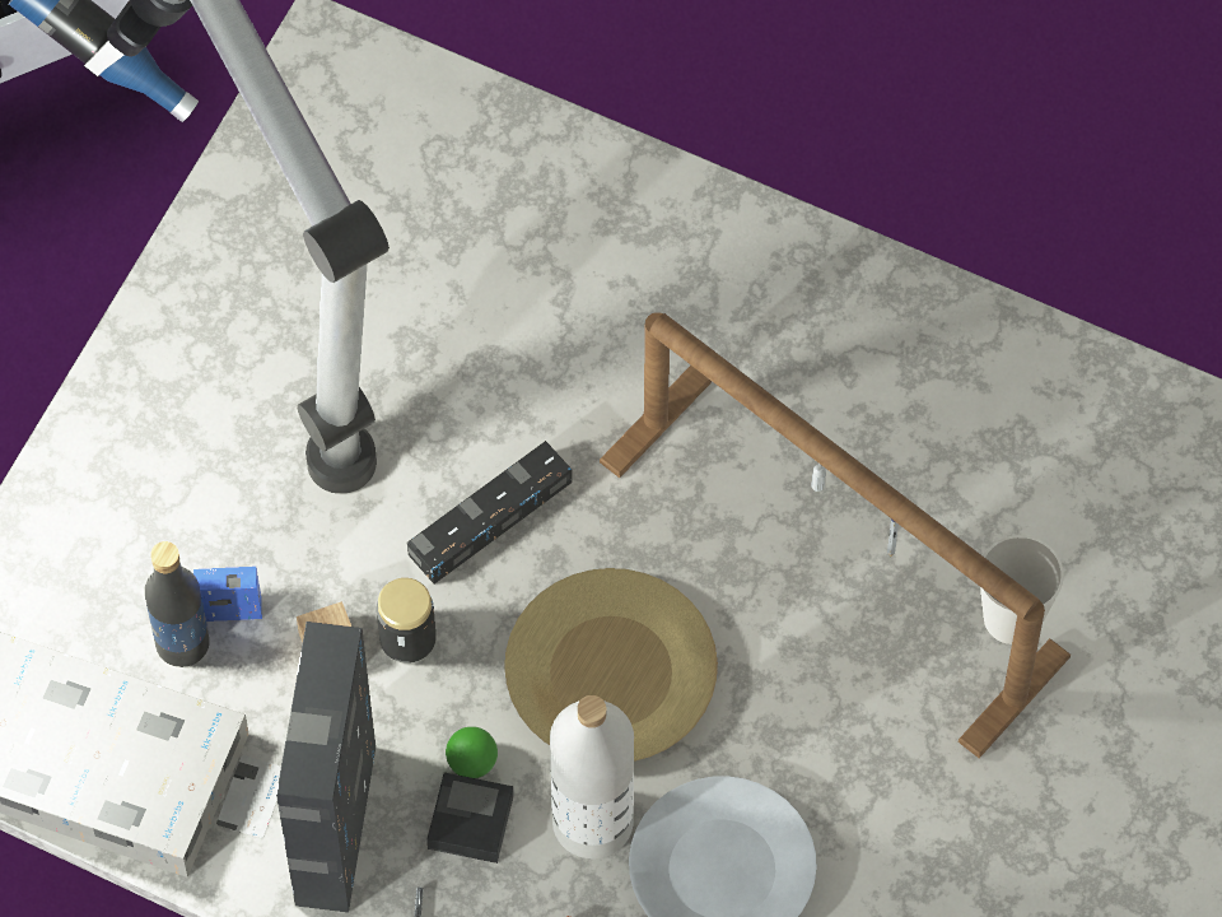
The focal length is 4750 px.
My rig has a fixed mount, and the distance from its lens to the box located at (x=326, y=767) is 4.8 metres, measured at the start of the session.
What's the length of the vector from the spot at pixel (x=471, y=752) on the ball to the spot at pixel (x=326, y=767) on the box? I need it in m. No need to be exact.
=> 0.3 metres
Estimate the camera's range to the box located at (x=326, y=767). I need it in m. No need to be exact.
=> 4.8 metres
